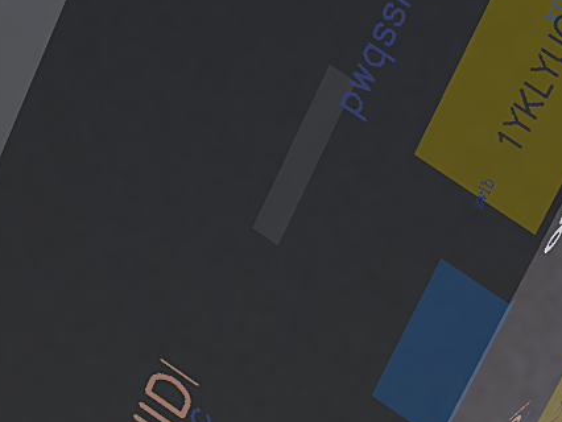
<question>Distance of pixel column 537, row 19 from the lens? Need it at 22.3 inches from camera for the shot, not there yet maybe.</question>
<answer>It's 18.5 inches away.</answer>
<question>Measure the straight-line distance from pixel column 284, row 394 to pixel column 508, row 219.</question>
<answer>It's about 1.7 inches.</answer>
